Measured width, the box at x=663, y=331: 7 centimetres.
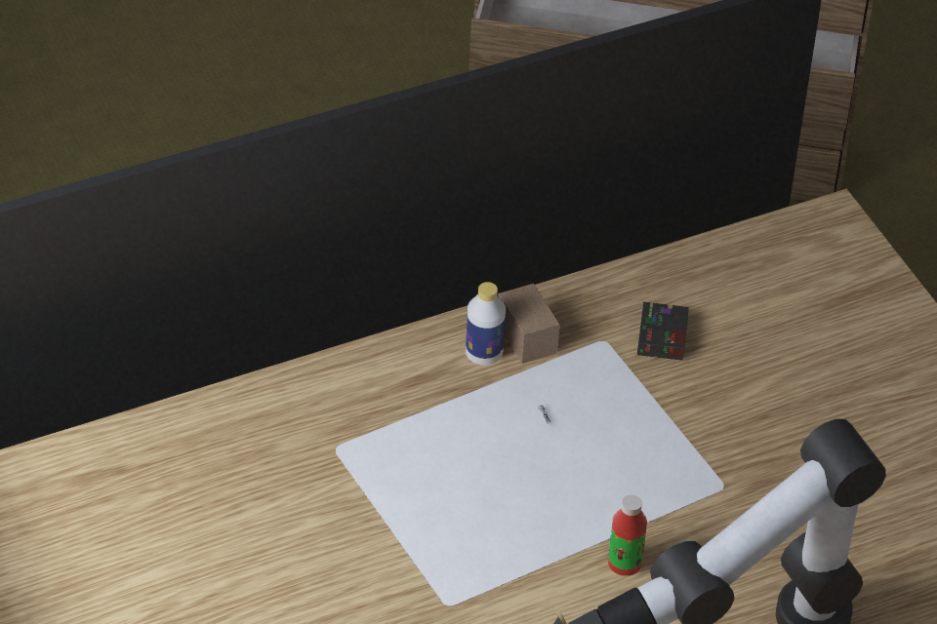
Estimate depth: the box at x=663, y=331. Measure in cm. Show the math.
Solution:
Real span: about 7.0 cm, as given
Edge pixels: (641, 328), (685, 333)
Span in the image = sqrt((685 - 641)^2 + (333 - 328)^2) = 44 px
Focal length: about 3000 px
Distance from the camera = focal length * real span / span in the image = 3000 * 7.0 / 44 = 477.3 cm
